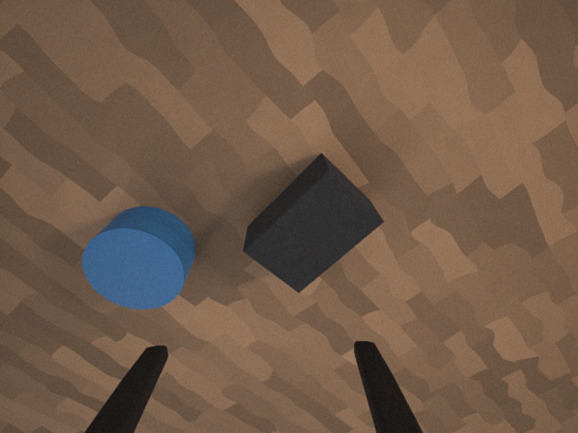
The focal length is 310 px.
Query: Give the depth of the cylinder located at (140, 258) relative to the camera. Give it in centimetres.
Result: 18.7 centimeters.
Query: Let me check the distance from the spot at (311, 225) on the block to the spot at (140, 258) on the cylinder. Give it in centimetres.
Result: 10.3 centimeters.
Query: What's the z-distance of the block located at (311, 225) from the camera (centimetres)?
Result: 17.7 centimeters.
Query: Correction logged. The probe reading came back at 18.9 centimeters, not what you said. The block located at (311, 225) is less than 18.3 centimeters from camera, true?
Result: No.
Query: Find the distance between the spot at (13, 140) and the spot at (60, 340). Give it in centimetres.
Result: 17.4 centimeters.
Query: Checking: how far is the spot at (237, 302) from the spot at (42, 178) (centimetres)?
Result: 16.3 centimeters.
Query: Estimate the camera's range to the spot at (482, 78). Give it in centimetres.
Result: 18.9 centimeters.
